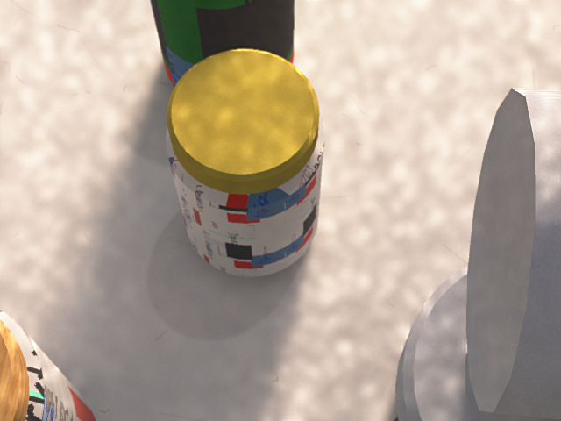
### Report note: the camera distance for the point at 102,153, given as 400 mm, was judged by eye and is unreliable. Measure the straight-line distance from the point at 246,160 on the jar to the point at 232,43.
Approximately 89 mm.

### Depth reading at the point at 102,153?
451 mm from the camera.

